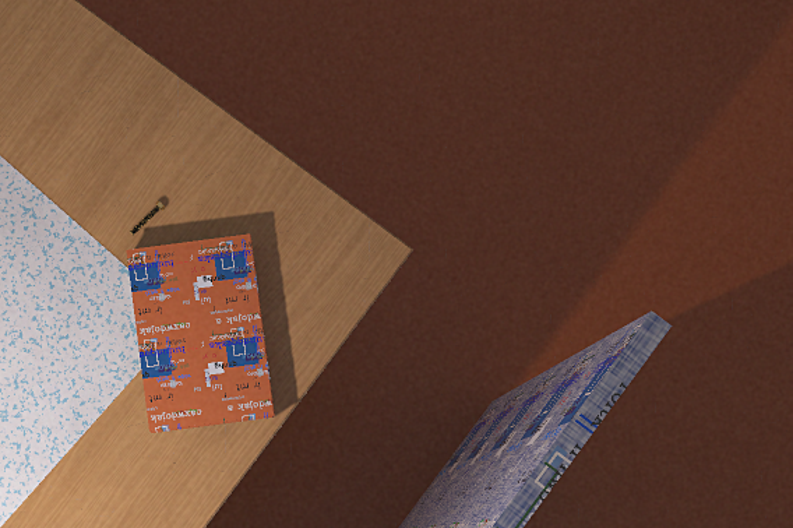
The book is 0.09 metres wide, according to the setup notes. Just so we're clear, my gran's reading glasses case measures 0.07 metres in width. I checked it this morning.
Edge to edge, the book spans 0.09 metres.
